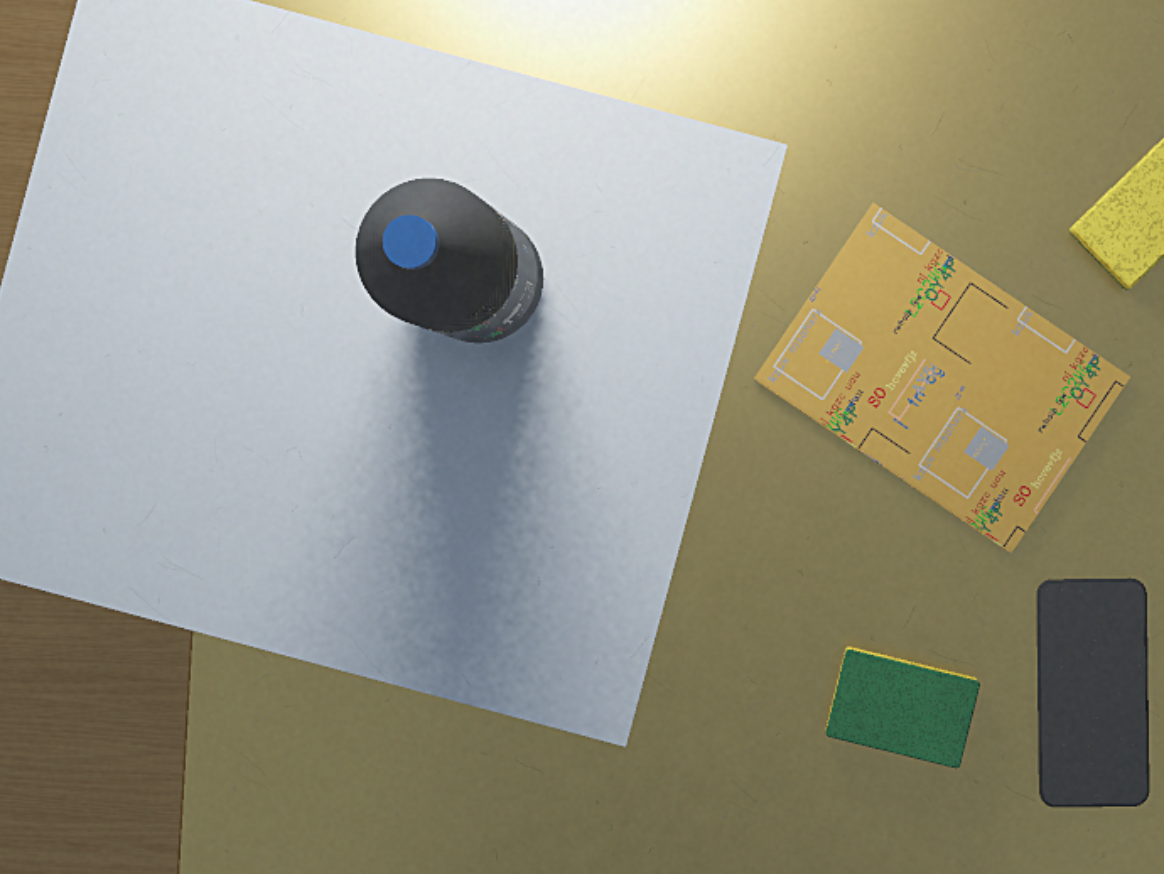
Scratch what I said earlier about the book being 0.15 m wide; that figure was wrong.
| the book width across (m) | 0.14 |
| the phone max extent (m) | 0.15 |
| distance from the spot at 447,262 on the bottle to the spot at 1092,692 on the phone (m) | 0.55 |
